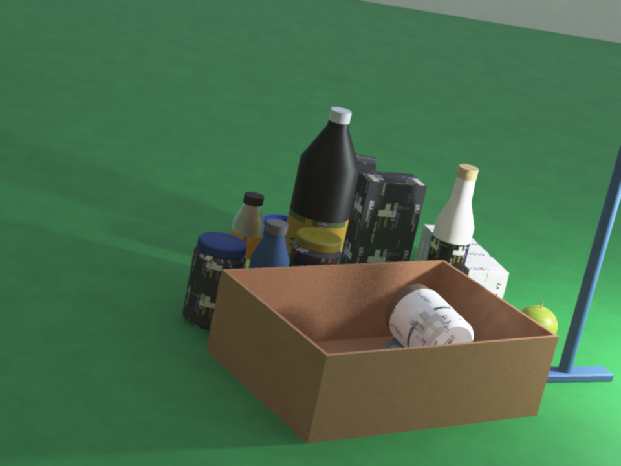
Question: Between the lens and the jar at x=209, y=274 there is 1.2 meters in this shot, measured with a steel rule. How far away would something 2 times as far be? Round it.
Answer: 2.4 meters

